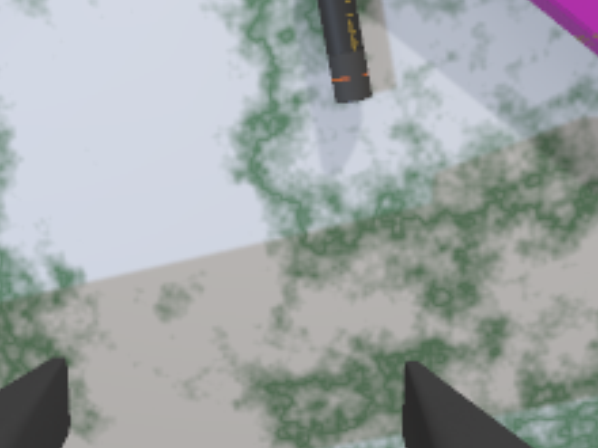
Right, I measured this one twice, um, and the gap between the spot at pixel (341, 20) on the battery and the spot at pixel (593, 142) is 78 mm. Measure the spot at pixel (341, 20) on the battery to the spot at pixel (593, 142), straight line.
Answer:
Straight line: 78 mm.
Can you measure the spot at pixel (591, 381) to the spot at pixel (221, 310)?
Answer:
I get 108 mm.
